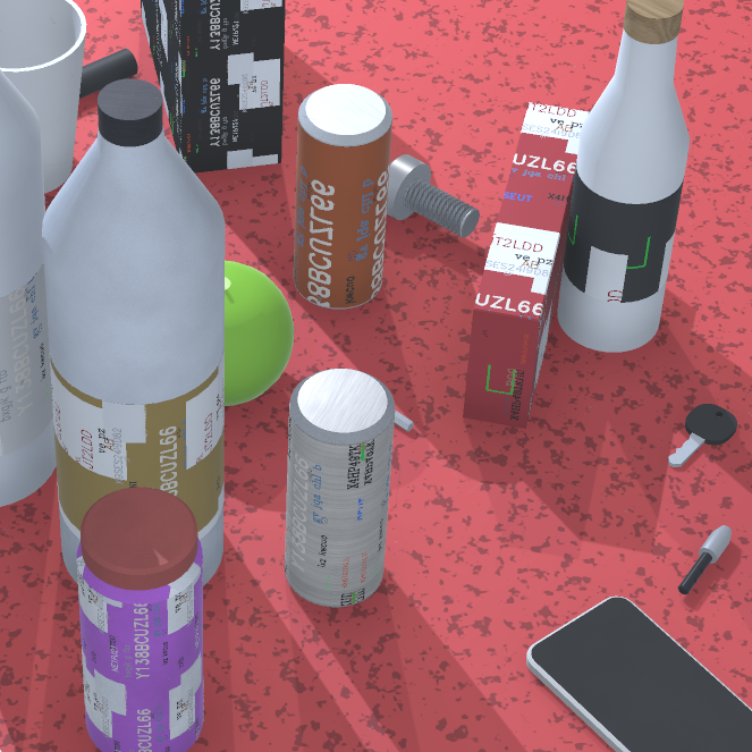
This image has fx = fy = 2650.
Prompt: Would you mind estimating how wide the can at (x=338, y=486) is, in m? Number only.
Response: 0.05

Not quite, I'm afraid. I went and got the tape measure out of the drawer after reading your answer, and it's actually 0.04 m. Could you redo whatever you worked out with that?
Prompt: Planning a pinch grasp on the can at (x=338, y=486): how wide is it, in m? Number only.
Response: 0.04

